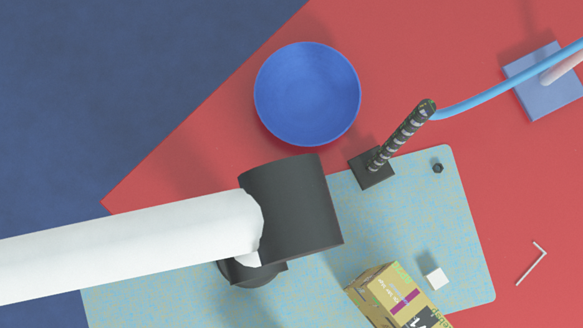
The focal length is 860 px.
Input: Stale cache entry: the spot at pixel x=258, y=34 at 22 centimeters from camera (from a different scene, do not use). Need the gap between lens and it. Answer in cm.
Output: 234
